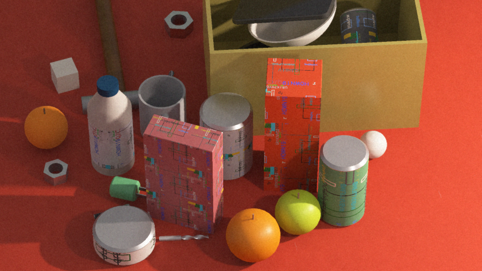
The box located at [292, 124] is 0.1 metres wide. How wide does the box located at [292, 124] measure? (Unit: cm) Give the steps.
True span ≈ 10.0 cm (your figure)
There's nothing to calculate: the width is 10.0 cm.
